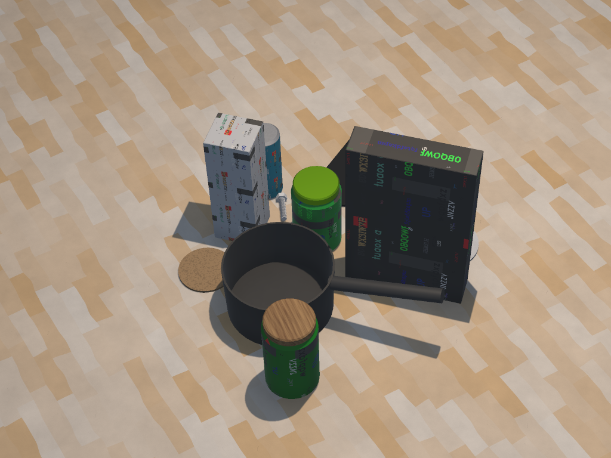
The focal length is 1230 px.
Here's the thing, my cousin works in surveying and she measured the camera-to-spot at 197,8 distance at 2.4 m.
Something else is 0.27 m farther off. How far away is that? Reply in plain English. Going by the figure you gave, it's 2.67 m.
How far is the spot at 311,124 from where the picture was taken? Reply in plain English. 2.19 m.
